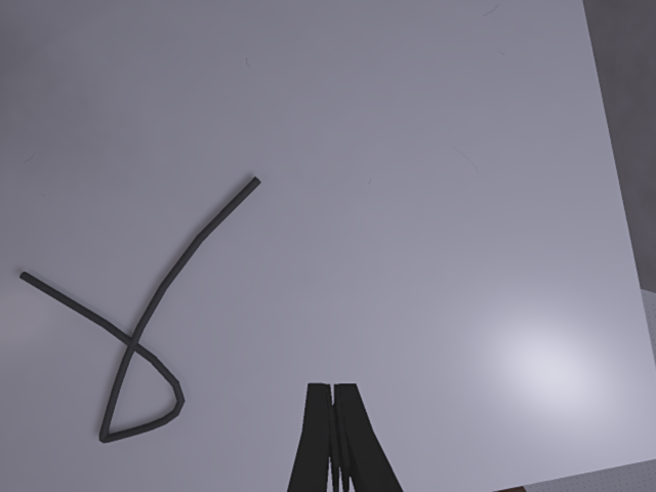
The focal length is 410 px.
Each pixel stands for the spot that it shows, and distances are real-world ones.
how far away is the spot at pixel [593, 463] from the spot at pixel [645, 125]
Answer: ~40.5 cm
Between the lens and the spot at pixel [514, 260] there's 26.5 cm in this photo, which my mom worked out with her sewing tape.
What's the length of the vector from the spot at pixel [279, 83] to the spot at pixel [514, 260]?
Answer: I get 18 cm.
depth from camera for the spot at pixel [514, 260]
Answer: The depth is 26.5 cm.
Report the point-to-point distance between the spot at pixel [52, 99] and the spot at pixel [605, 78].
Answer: 58.9 cm
